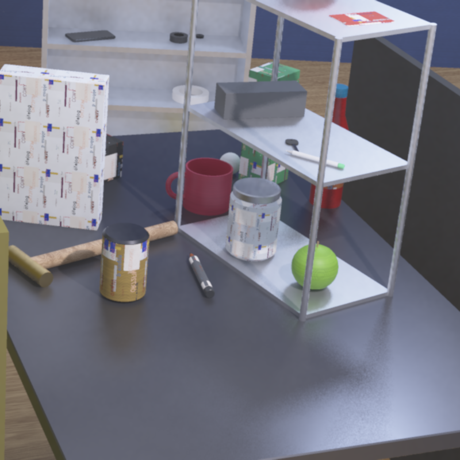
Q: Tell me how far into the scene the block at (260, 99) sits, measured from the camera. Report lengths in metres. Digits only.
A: 2.25
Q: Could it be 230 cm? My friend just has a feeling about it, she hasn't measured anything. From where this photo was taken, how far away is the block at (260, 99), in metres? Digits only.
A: 2.25
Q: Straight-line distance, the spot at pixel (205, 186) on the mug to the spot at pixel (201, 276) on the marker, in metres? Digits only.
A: 0.27
